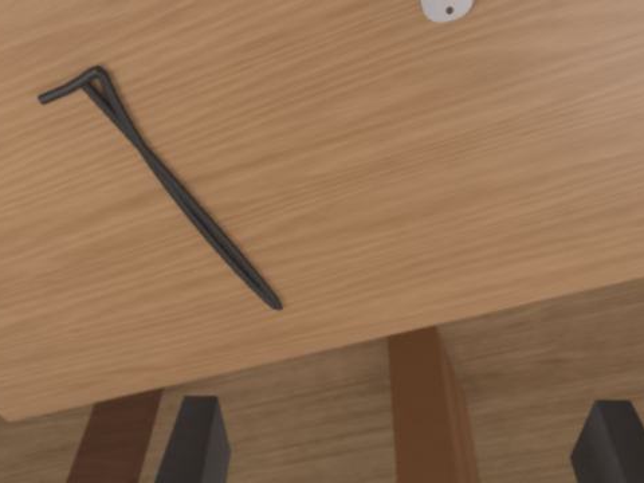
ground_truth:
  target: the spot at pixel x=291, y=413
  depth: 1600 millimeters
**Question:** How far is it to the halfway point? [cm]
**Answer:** That comes to 80 centimetres.

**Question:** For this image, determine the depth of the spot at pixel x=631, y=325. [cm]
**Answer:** 133.7 centimetres.

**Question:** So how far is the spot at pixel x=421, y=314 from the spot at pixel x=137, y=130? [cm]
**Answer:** It comes to 18.7 centimetres.

